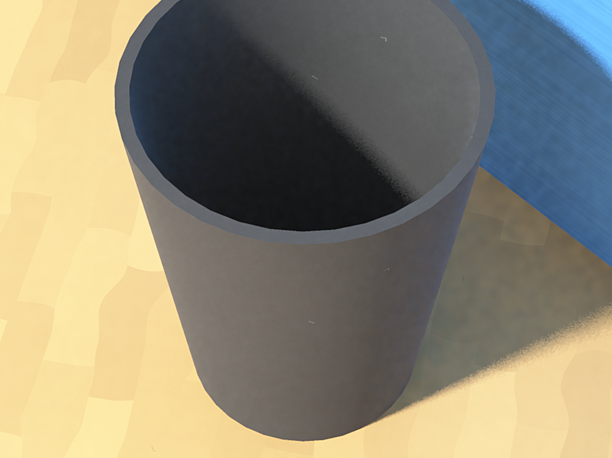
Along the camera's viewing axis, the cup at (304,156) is 47.6 cm out.
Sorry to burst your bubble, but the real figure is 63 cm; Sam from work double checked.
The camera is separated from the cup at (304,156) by 63 cm.
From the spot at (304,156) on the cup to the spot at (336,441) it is 8.8 cm.
